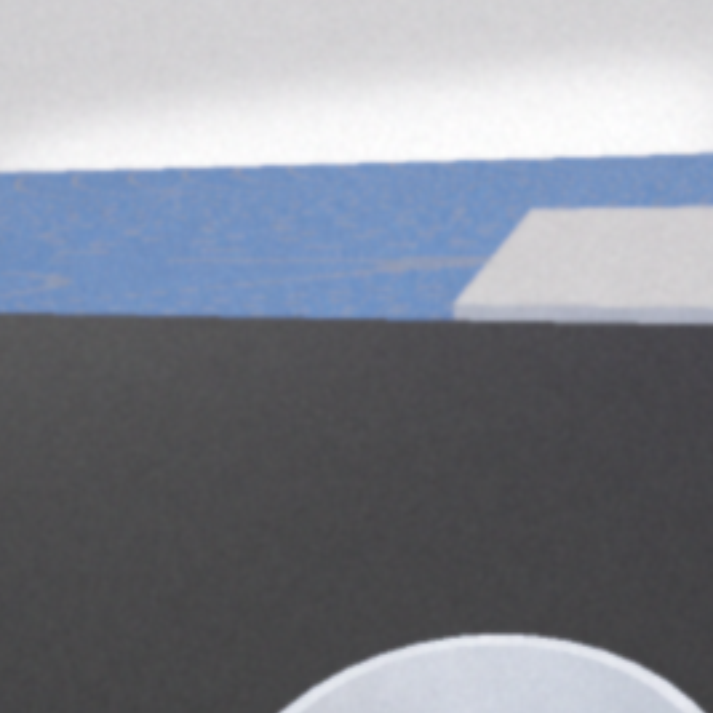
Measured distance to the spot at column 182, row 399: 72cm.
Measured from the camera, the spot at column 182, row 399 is 72cm away.
